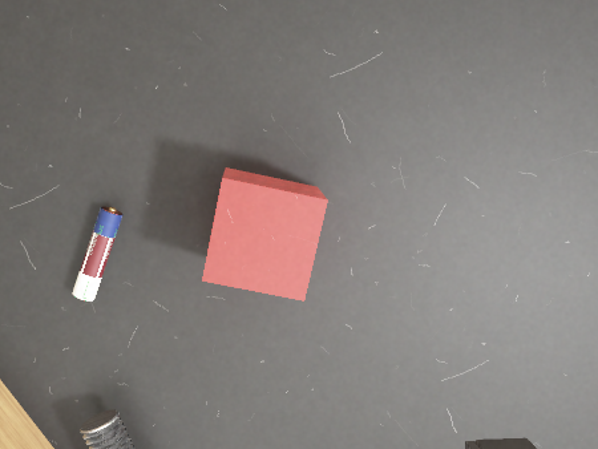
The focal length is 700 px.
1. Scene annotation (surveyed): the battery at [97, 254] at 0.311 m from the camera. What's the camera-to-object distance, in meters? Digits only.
0.311
